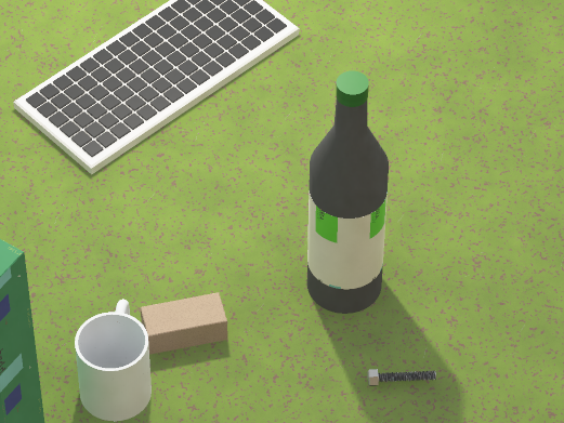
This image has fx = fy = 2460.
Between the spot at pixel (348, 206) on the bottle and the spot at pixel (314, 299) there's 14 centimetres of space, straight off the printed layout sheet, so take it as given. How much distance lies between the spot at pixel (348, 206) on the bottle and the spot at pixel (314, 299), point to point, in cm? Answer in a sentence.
In the real scene, the spot at pixel (348, 206) on the bottle and the spot at pixel (314, 299) are separated by 14 centimetres, point to point.
